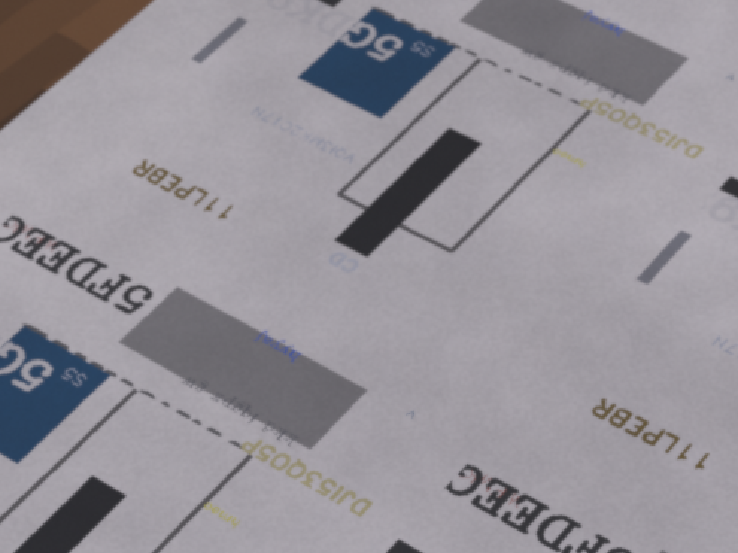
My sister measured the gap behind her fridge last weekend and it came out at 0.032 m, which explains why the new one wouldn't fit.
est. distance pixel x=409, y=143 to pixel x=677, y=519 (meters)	0.1
